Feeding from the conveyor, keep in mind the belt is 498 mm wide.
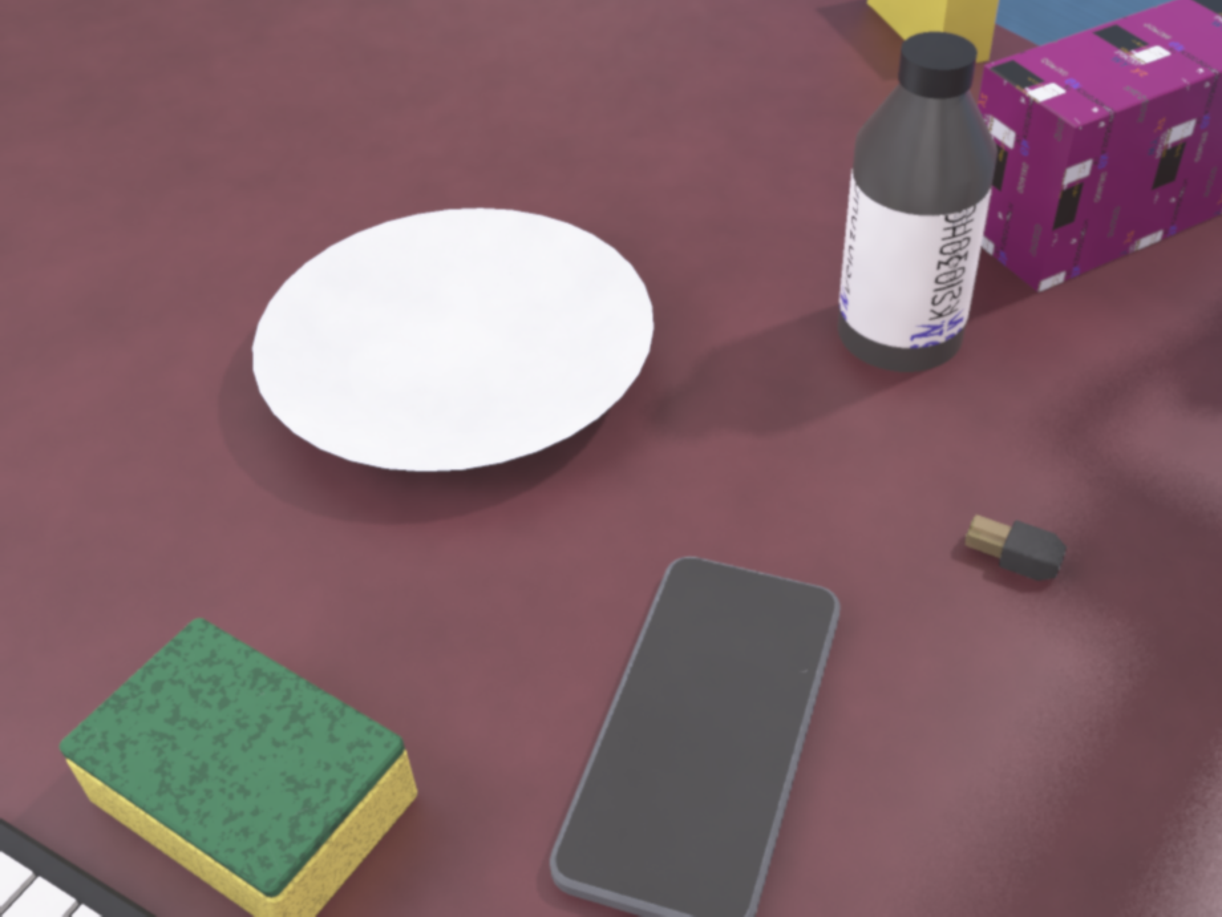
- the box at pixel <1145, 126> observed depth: 621 mm
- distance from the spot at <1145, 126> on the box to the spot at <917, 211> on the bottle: 140 mm
